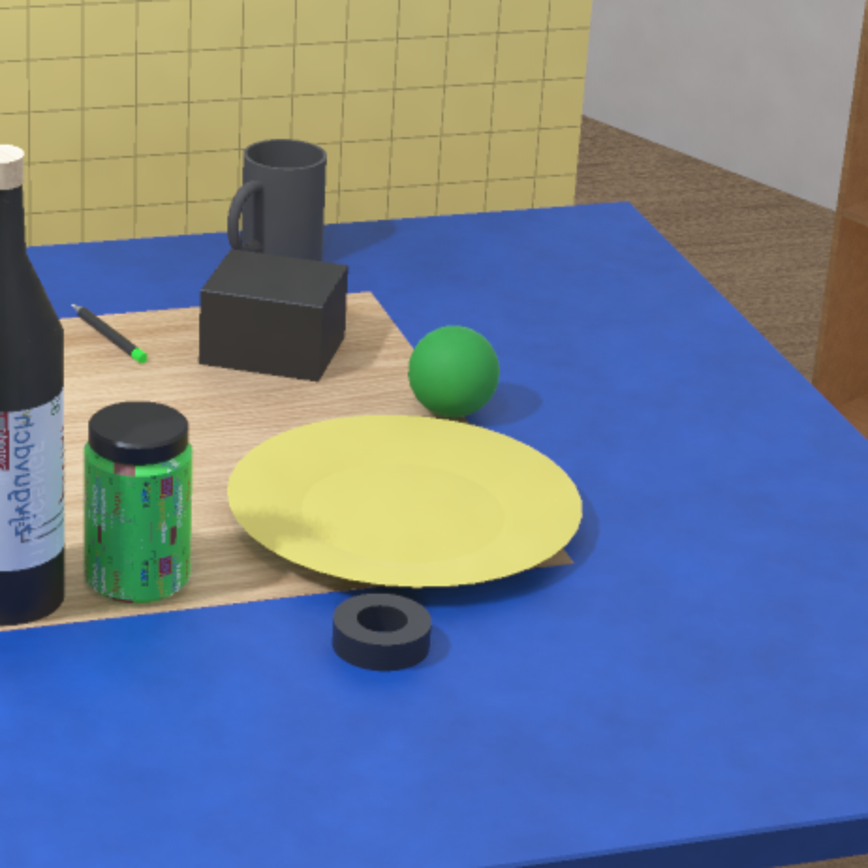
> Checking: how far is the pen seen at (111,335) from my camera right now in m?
1.99 m
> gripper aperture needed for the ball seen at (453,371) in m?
0.06 m
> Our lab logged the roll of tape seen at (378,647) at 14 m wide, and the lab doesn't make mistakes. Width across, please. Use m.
14 m can't be right. It looks like about 0.06 m.
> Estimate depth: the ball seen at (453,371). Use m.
1.86 m
